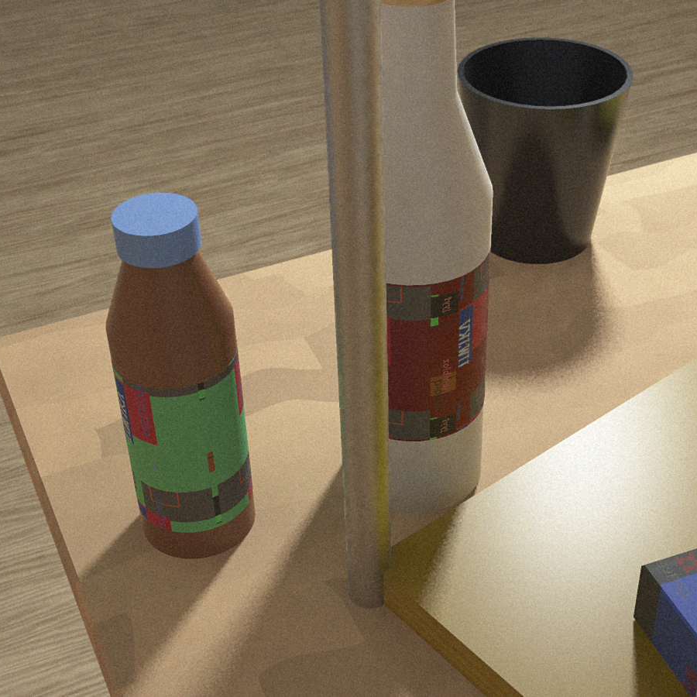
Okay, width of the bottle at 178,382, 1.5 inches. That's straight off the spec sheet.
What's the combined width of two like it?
3 inches.

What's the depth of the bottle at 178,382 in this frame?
About 14.5 inches.

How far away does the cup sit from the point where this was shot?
About 20.1 inches.

